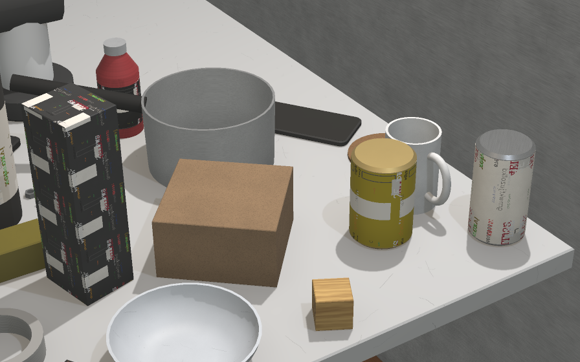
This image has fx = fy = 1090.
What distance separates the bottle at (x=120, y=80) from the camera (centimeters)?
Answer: The camera sees the bottle at (x=120, y=80) at a depth of 143.4 centimeters.
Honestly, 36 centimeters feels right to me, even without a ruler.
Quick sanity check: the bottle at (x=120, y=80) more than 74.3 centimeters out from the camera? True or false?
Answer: True.
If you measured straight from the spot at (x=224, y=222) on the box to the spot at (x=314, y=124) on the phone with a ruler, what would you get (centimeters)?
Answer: The segment joining the spot at (x=224, y=222) on the box and the spot at (x=314, y=124) on the phone has a length of 35.7 centimeters.
